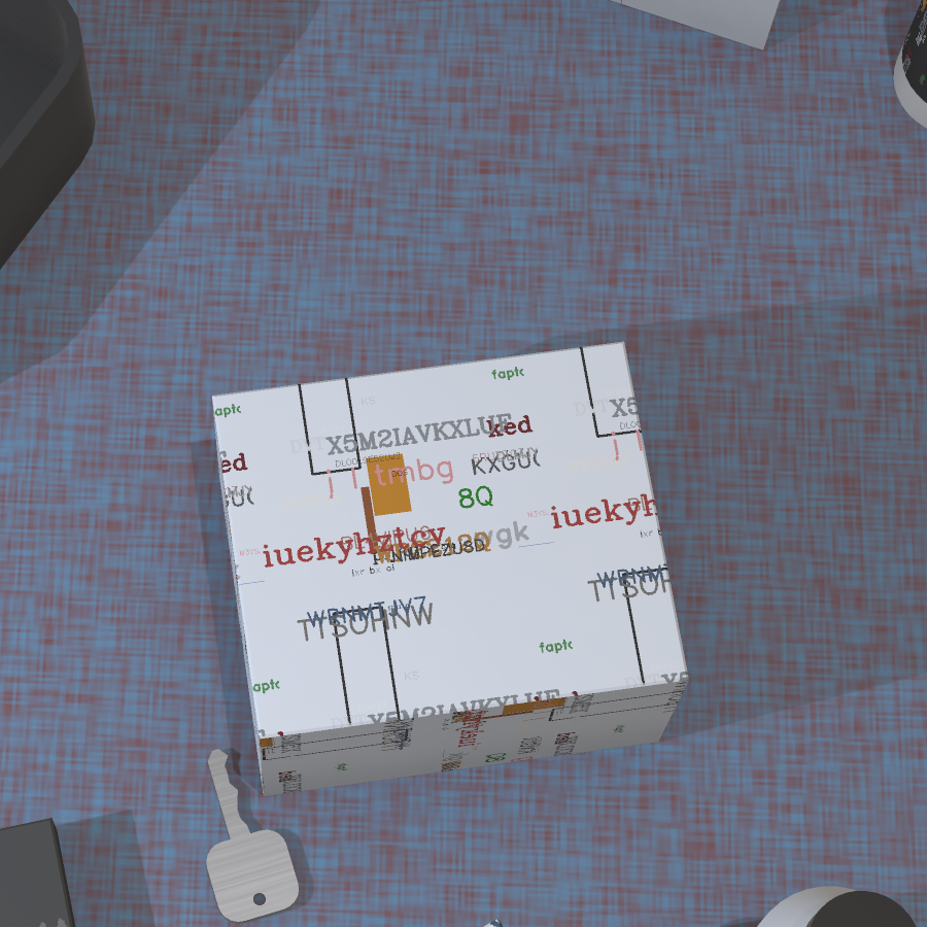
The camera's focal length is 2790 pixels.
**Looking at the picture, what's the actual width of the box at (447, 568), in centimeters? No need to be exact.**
roughly 13 centimetres

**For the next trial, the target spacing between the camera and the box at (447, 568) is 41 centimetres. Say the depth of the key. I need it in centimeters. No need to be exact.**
roughly 88 centimetres

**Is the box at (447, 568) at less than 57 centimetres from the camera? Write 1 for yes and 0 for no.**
0

